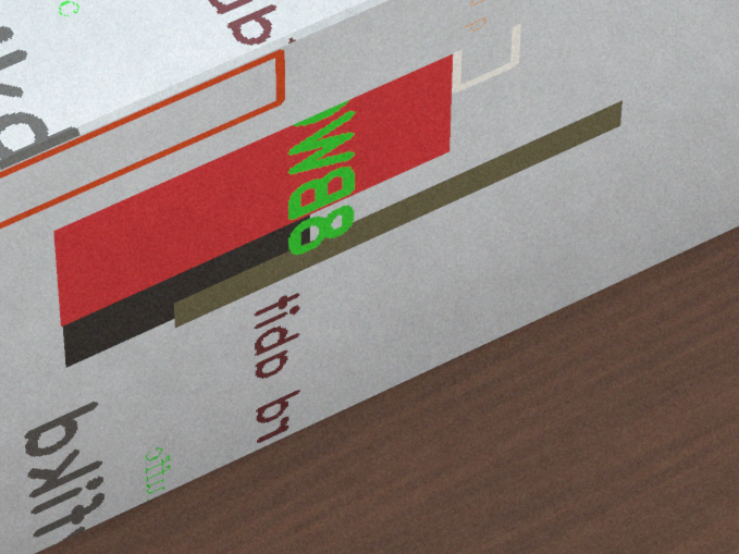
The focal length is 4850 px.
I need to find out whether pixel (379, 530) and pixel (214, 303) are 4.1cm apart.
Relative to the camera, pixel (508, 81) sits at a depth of 65.5cm.
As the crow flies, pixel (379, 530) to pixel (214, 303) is 4.8cm.
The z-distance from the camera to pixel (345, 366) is 68.7cm.
